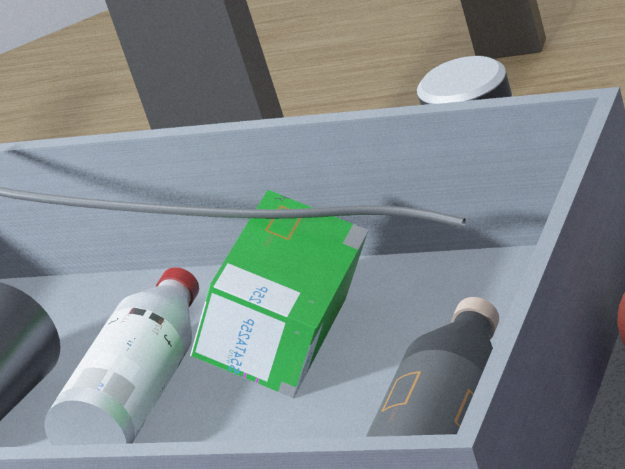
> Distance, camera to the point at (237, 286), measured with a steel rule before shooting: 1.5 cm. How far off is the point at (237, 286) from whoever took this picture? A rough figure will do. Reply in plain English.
It looks closer to 1.5 meters, so I'd double-check that 1.5 cm.
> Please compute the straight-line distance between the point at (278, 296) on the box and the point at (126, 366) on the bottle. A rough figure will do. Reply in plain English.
0.1 meters or so.
